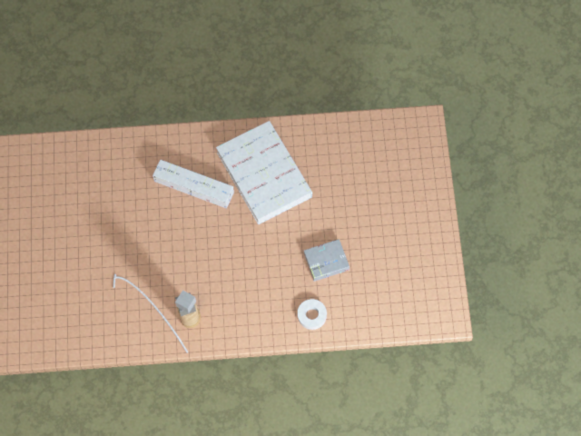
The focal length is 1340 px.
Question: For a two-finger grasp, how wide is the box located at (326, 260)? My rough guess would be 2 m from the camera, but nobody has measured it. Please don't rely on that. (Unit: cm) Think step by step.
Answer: Distance ≈ 317.0 cm
Edges: (308, 266), (344, 254)
Size in pixels = √((344 - 308)² + (266 - 254)²) = 38 px
Real size = distance × size in pixels / focal length = 317.0 × 38 / 1340 = 9.0 cm
